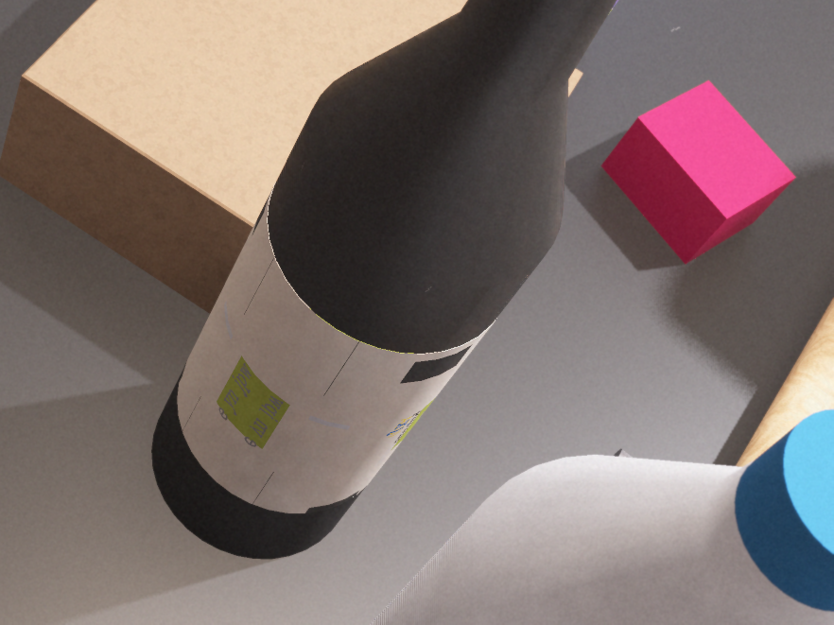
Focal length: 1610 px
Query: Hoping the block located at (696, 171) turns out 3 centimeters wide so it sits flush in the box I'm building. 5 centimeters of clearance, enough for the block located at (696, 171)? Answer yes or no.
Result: no
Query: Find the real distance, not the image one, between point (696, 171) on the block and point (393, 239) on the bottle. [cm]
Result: 31 centimeters
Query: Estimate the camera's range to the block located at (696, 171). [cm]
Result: 69 centimeters
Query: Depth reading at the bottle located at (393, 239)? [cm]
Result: 41 centimeters
